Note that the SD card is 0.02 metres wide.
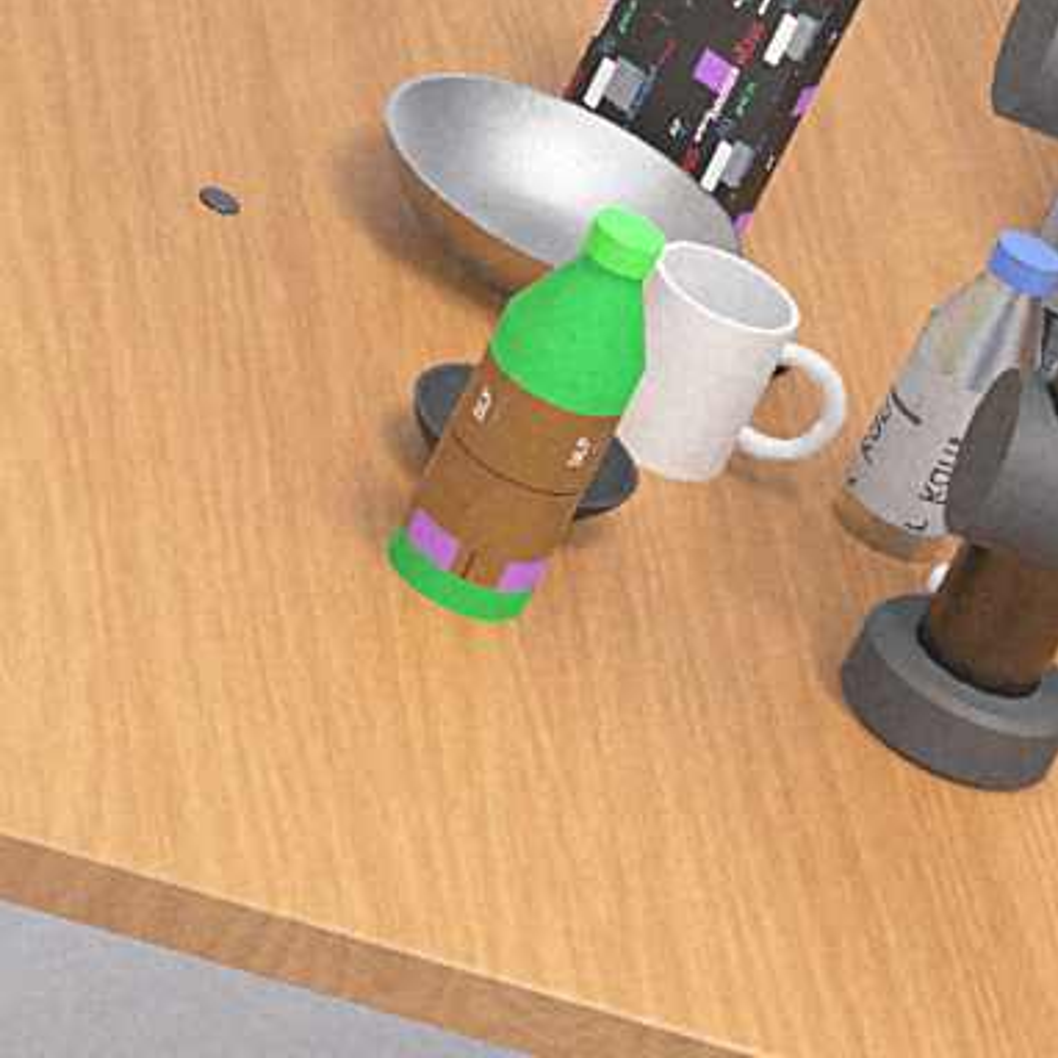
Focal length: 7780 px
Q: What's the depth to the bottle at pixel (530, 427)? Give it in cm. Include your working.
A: Real size ≈ 6.0 cm
Edge pixels: (471, 377), (607, 445)
Size in the image = √((607 - 471)² + (445 - 377)²) = 152 px
Depth = focal length · real size / size in the image = 7780 · 6.0 / 152 = 307.1 cm
